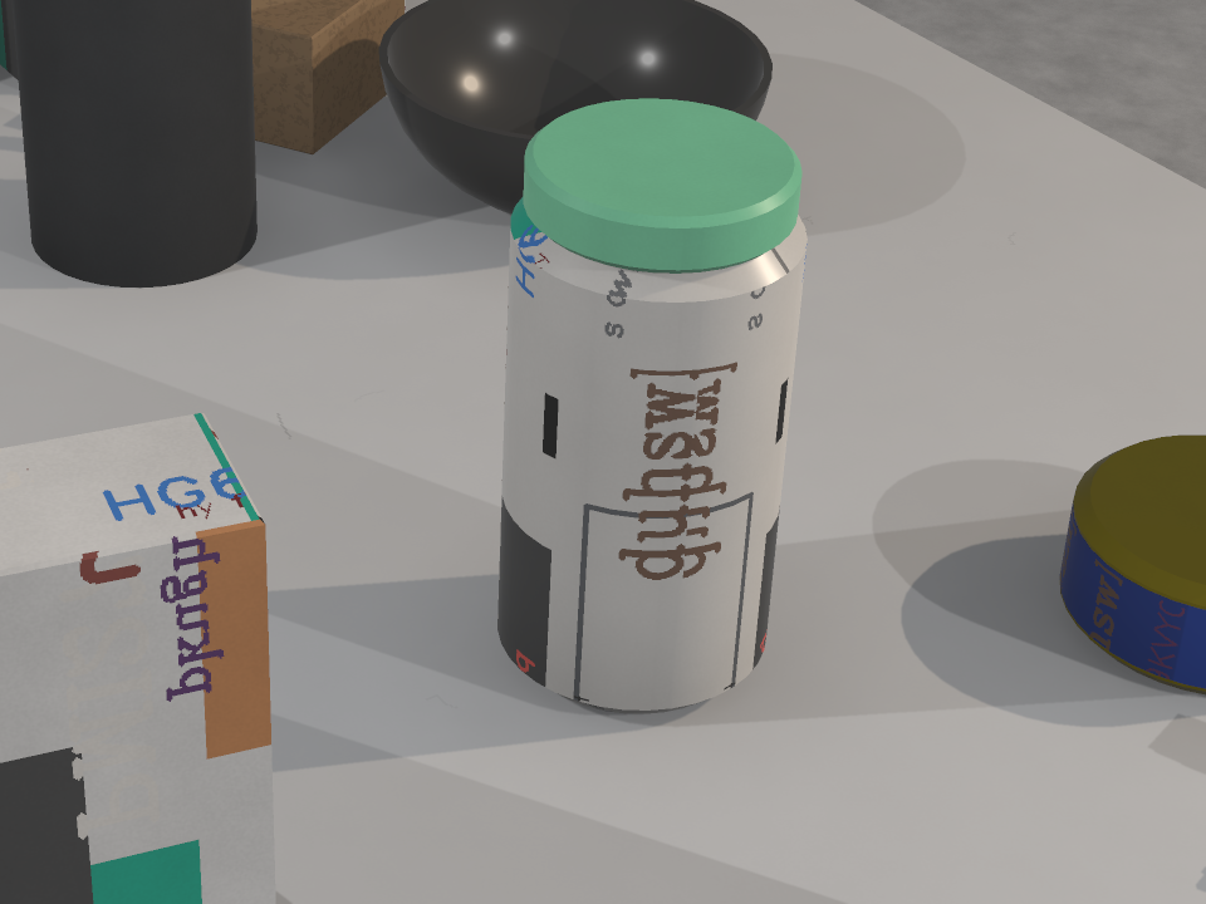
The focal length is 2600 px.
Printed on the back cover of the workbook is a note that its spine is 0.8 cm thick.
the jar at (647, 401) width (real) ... 7 cm.
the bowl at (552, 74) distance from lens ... 96 cm.
